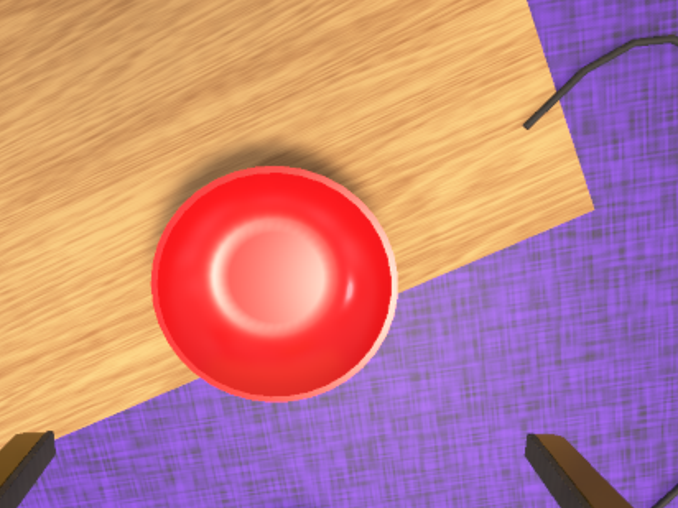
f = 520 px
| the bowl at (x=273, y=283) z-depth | 26.3 cm |
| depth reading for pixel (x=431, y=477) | 30.2 cm |
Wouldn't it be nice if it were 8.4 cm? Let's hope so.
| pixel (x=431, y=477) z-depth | 30.2 cm |
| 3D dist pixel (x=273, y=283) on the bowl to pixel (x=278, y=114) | 8.4 cm |
